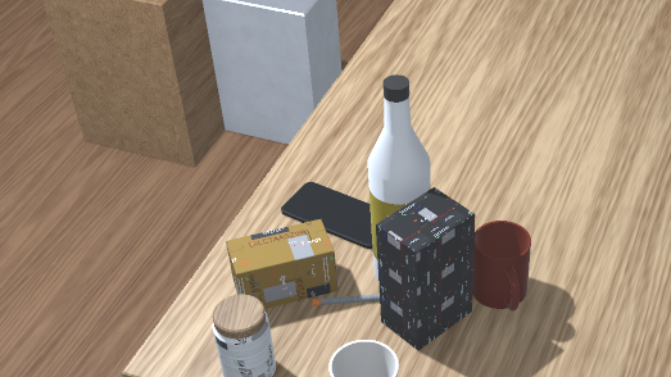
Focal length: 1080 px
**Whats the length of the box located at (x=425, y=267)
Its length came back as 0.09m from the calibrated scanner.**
0.09m

